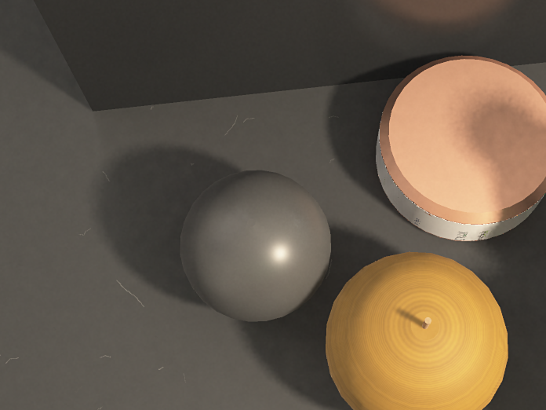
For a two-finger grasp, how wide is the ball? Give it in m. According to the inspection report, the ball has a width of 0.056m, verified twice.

0.056m

